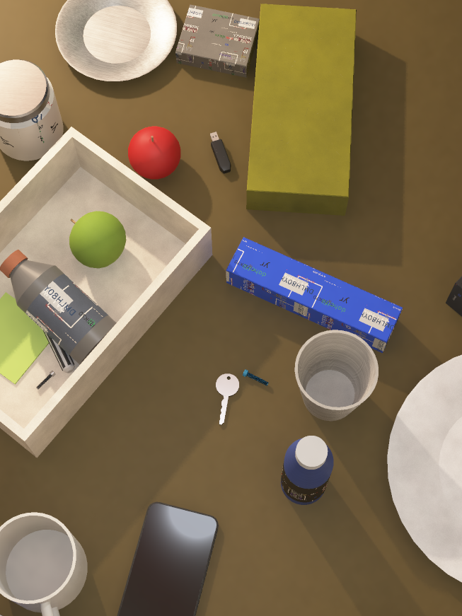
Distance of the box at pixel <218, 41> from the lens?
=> 136.6 centimeters
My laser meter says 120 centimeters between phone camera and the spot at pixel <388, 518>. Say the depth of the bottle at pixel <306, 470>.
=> 109.1 centimeters
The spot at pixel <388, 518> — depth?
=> 120 centimeters
